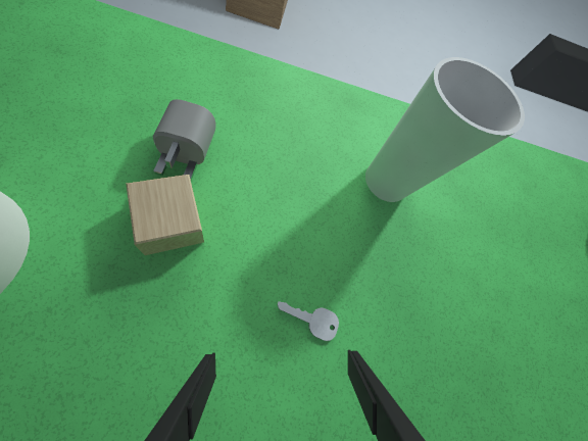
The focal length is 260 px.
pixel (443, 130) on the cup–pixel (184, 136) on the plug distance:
7 inches
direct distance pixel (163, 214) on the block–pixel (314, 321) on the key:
5.1 inches
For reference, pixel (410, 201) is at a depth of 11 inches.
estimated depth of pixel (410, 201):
11 inches
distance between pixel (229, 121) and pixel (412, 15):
87.9 inches
